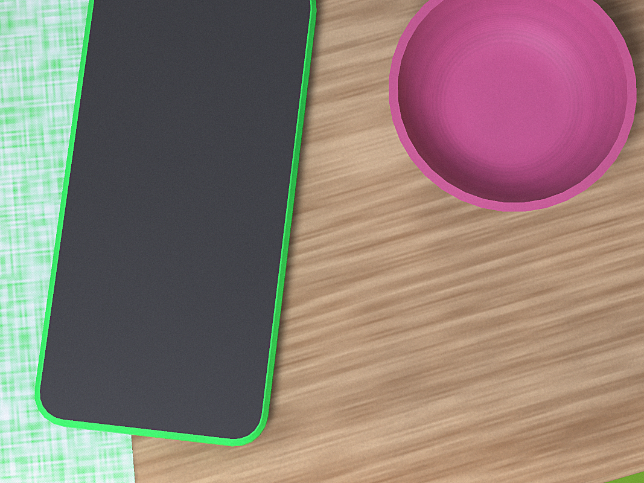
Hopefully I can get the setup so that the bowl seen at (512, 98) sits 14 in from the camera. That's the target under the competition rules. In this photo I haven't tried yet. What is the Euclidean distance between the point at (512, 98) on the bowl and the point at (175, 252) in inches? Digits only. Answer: 4.9
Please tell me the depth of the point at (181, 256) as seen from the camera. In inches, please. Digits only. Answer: 25.7
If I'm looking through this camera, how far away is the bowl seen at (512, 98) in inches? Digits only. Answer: 26.2
